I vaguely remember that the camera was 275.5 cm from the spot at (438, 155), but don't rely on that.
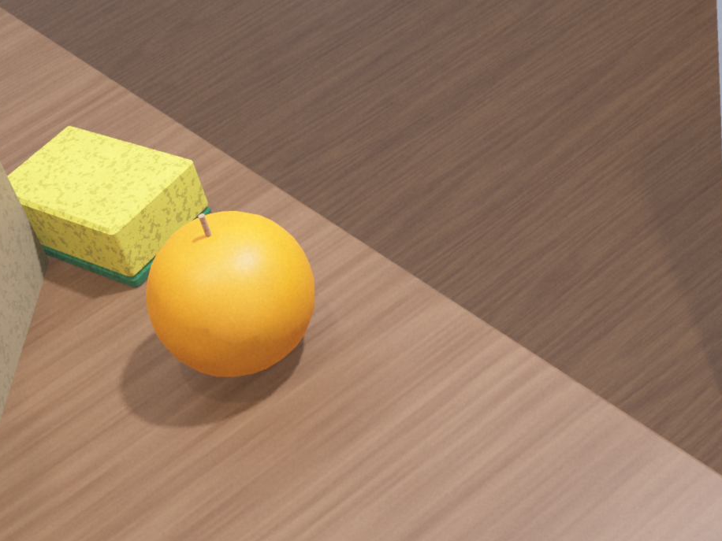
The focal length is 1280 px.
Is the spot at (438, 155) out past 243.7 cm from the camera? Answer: no
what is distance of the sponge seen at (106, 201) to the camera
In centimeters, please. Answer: Its depth is about 59.6 cm.
